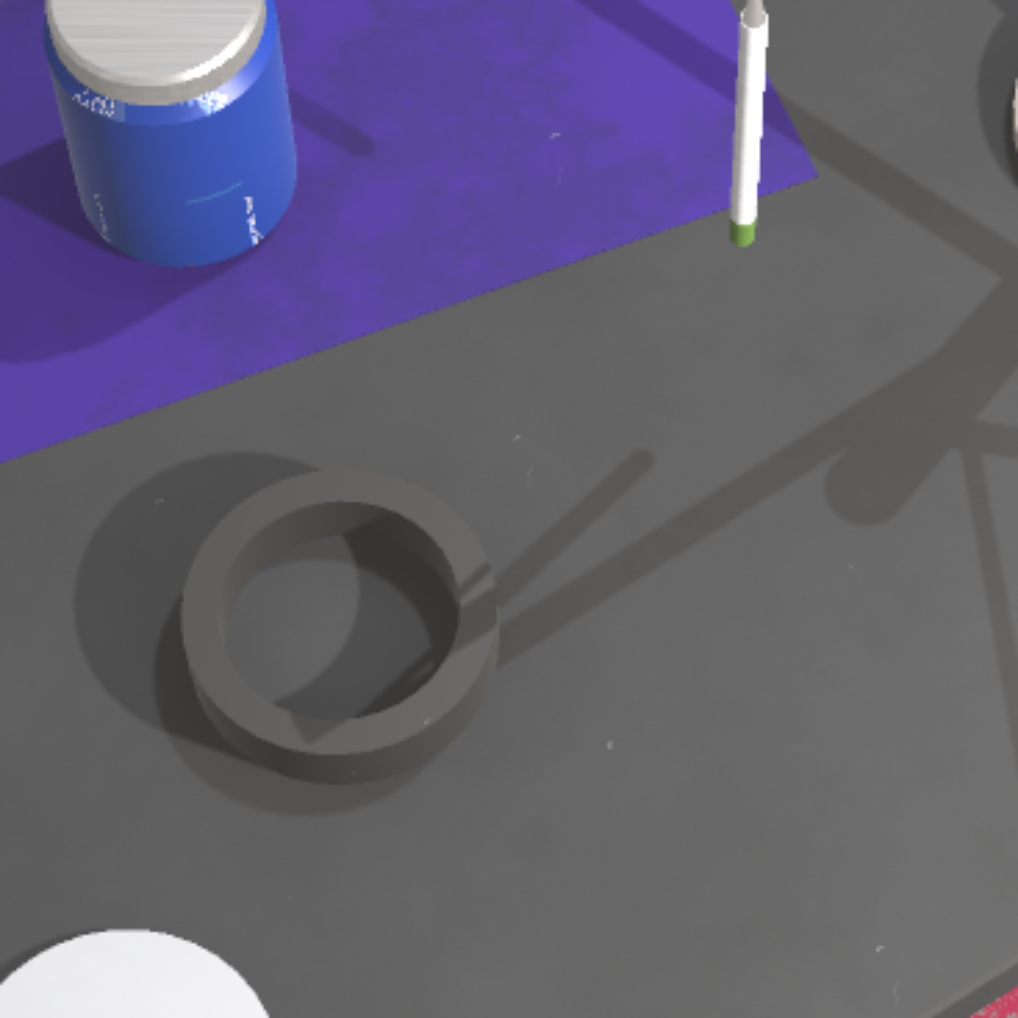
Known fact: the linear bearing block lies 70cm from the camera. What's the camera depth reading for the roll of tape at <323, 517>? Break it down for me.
True span ≈ 9.8 cm
Opposite edges: (184, 626), (497, 626)
Span in the image = 497 − 184 = 313 px
Focal length ≈ 3810 px
Depth = focal length × true span ÷ span in the image = 3810 × 9.8 ÷ 313 = 119.3 cm
